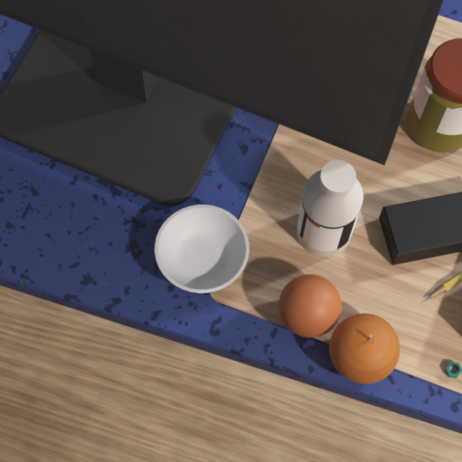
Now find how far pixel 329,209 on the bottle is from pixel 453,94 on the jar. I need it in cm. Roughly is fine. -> 16cm.
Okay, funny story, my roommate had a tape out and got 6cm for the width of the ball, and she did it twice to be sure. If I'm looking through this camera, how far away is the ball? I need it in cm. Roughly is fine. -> 94cm.
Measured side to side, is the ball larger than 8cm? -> No.
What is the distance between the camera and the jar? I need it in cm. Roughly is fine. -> 96cm.
